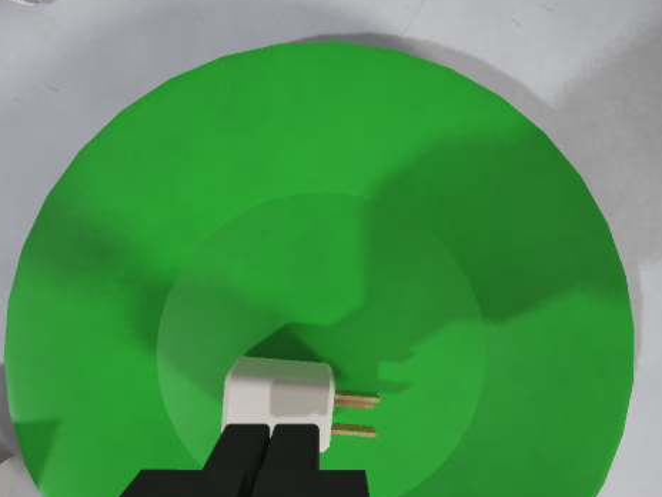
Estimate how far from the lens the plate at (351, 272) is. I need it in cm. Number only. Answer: 16.7
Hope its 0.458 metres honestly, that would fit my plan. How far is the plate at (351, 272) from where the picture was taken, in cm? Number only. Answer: 16.7
